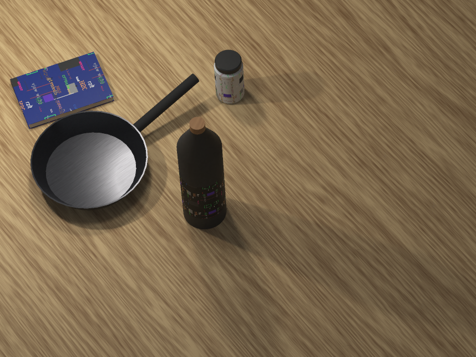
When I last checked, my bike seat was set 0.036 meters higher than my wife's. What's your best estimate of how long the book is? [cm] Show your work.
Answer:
Distance from the camera ≈ 413.0 cm
Opposite edges: (19, 104), (103, 76)
Apparent size = sqrt((103 - 19)^2 + (104 - 76)^2) = 89 px
Focal length ≈ 1960 px
Actual size = distance from the camera * apparent size / focal length = 413.0 * 89 / 1960 = 18.8 cm
